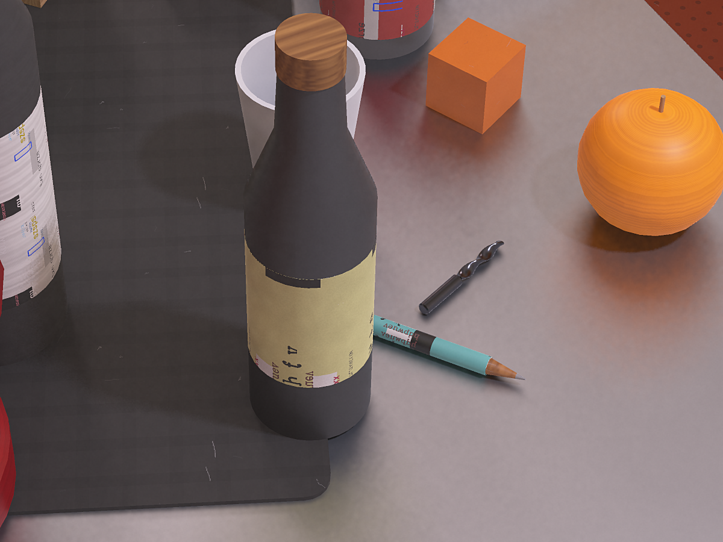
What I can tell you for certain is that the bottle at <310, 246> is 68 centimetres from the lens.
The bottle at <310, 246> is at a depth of 68 centimetres.
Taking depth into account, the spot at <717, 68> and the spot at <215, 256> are 96.6 centimetres apart.
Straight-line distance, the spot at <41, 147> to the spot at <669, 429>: 24.7 centimetres.
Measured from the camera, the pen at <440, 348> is 77.9 centimetres away.
